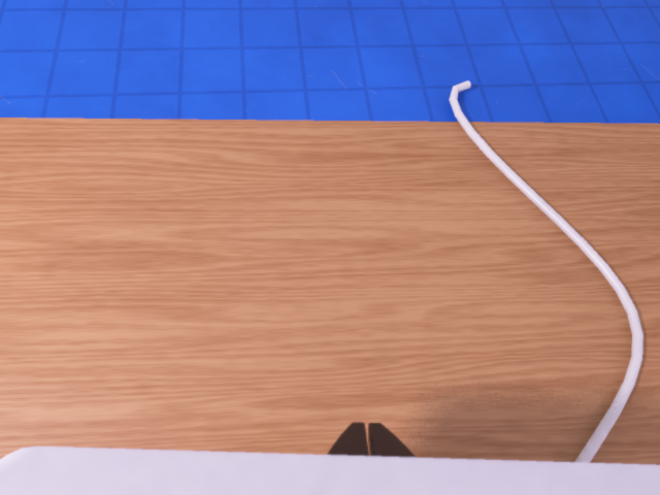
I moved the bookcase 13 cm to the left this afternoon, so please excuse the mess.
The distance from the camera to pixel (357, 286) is 24 cm.
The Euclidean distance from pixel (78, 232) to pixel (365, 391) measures 16 cm.
